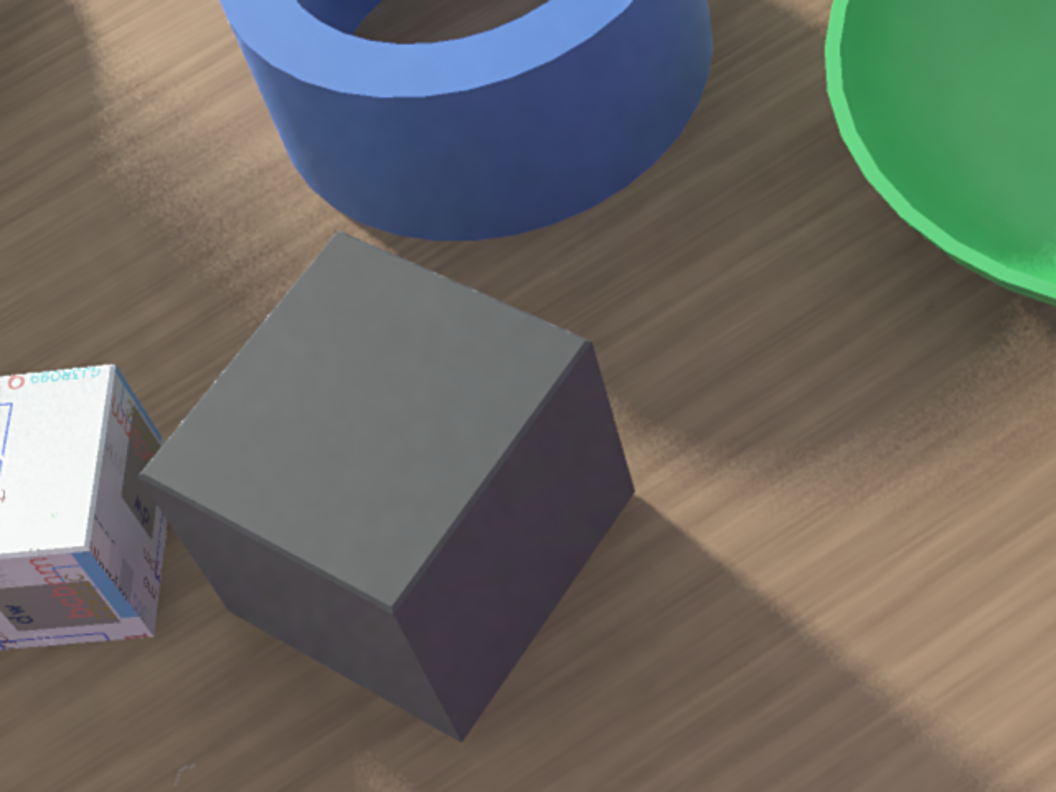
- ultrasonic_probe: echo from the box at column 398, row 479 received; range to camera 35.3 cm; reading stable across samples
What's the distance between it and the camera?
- 35.3 cm.
